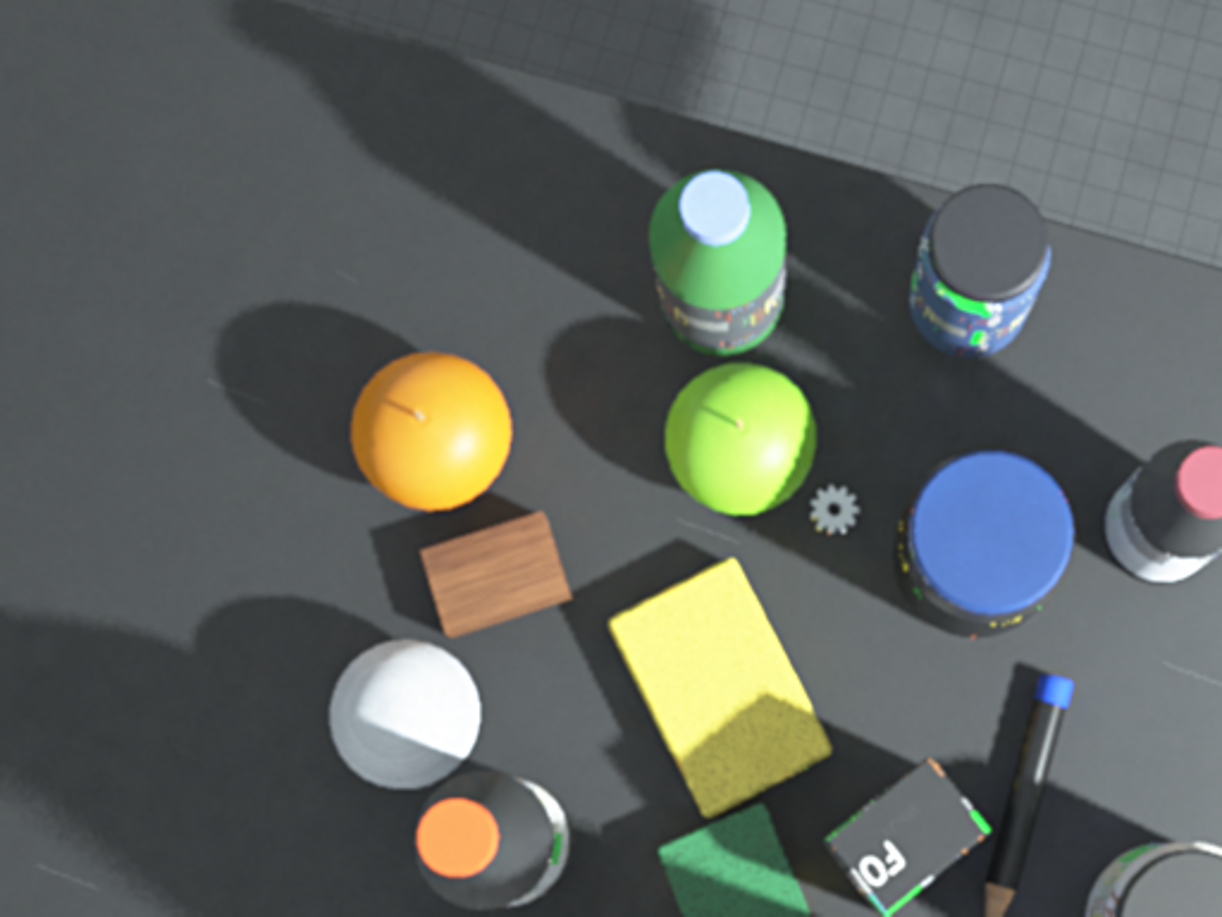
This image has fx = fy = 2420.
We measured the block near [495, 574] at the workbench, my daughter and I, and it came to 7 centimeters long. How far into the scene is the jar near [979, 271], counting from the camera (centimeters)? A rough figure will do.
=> 126 centimeters
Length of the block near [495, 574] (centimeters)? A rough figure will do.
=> 7 centimeters
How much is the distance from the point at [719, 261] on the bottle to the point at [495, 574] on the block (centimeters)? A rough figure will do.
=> 24 centimeters
